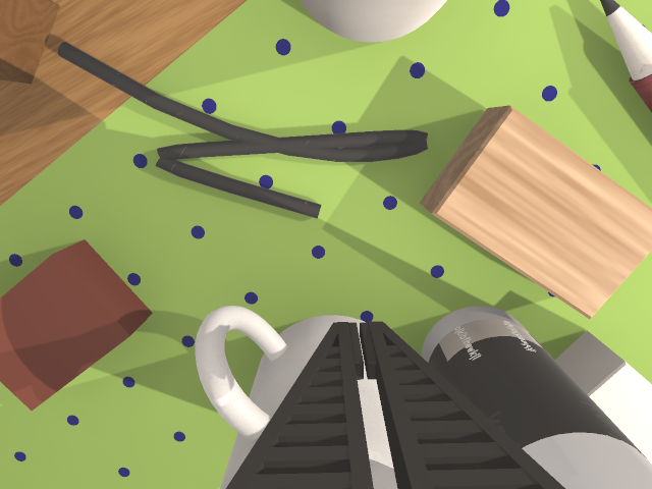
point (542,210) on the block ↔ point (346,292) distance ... 92 mm
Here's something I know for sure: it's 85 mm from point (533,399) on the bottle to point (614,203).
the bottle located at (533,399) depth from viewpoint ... 140 mm
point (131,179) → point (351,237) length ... 104 mm
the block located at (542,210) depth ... 171 mm
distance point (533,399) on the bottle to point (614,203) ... 85 mm
